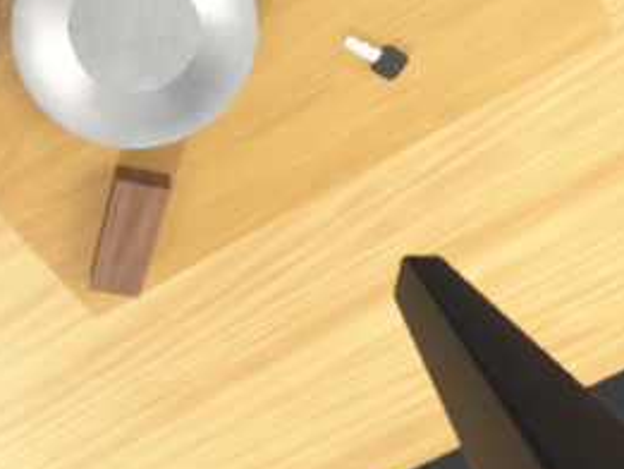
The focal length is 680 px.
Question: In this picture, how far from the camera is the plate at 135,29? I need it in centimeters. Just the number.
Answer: 39.1

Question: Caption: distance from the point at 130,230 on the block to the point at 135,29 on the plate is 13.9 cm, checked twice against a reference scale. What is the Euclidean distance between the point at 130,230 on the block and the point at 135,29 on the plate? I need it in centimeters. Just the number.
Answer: 13.9

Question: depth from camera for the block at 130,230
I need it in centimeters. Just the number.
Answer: 45.4

